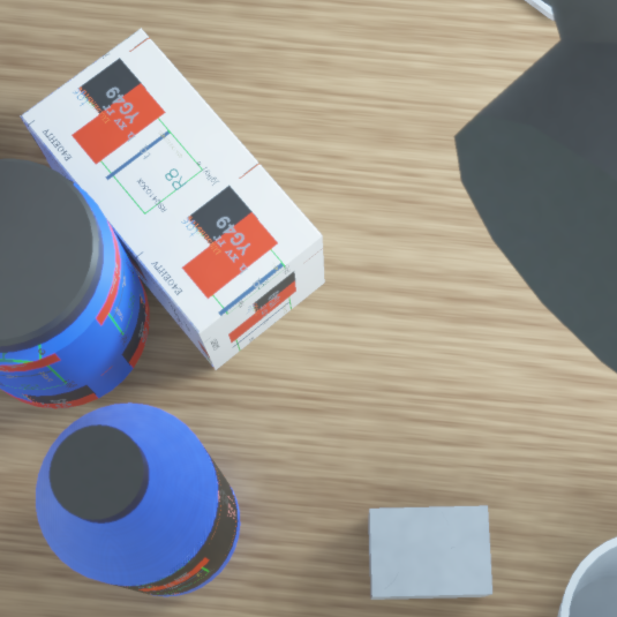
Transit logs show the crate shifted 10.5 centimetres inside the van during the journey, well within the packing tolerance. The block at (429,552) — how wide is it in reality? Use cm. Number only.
5.1

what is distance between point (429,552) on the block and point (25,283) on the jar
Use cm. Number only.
20.3

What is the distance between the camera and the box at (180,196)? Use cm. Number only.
55.2

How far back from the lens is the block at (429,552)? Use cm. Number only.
54.8

